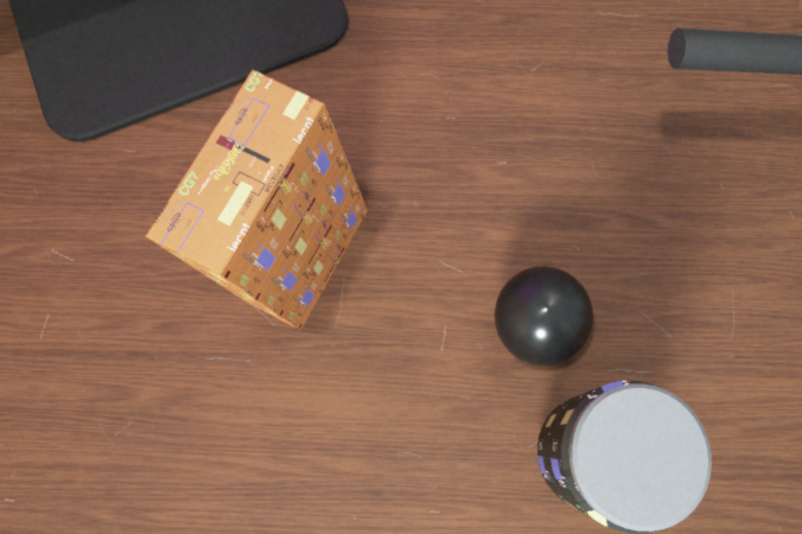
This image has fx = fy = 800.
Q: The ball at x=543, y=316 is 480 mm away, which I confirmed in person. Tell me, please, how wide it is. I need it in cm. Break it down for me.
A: Distance from the camera ≈ 48.0 cm (given)
Edges: (508, 280), (578, 351)
Size in the image = sqrt((578 - 508)^2 + (351 - 280)^2) = 100 px
Physical size = distance from the camera * size in the image / focal length = 48.0 * 100 / 800 = 6.0 cm
